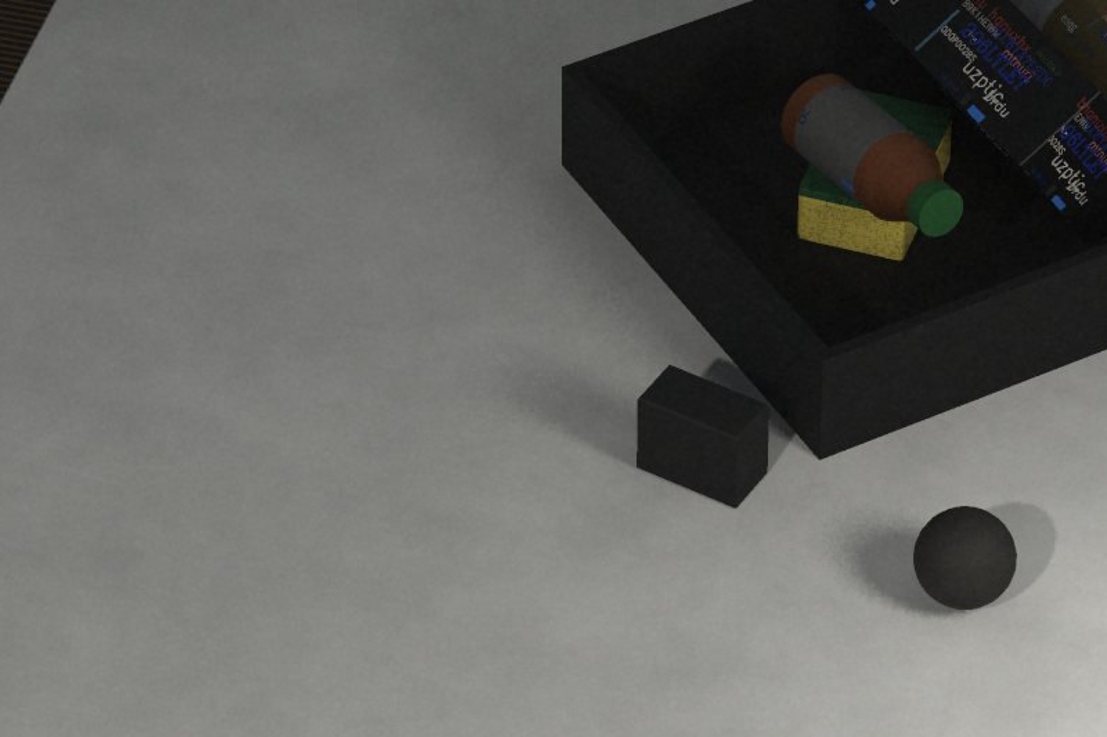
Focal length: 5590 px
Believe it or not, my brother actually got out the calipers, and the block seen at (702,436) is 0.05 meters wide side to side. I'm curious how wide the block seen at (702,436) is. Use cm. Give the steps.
Actual span ≈ 5.0 cm (from the question)
Answer: 5.0 cm
